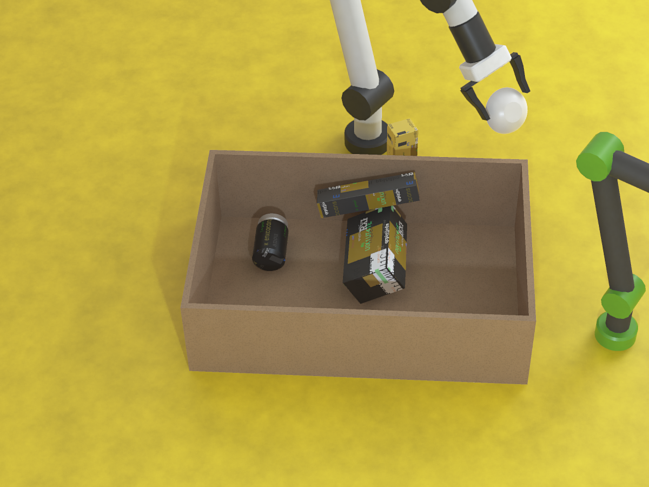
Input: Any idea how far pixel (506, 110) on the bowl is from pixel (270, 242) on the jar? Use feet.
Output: 1.6 feet
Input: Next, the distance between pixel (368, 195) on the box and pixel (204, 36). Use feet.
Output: 2.5 feet
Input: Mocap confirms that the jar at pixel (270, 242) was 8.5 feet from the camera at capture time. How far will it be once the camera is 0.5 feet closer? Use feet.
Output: 8 feet
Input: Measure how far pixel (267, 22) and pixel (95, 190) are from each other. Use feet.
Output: 2.1 feet
